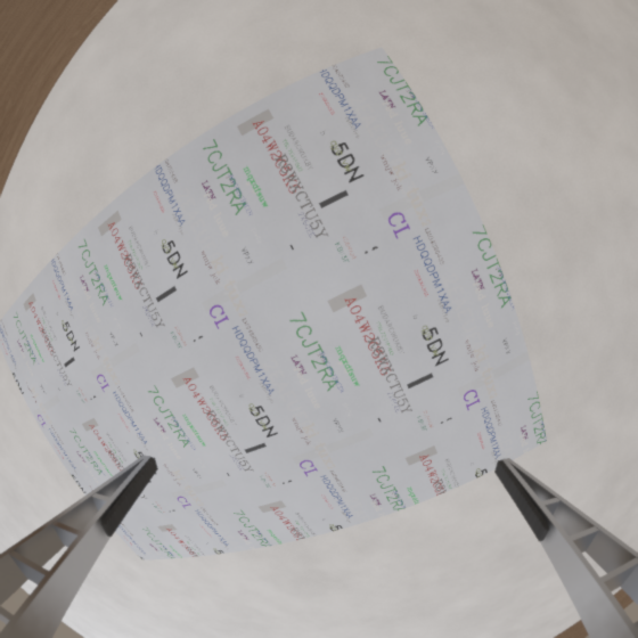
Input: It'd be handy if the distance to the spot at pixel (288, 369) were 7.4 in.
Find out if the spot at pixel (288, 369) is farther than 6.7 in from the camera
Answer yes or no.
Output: no
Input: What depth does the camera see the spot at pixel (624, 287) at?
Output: I'd say 4.8 in.
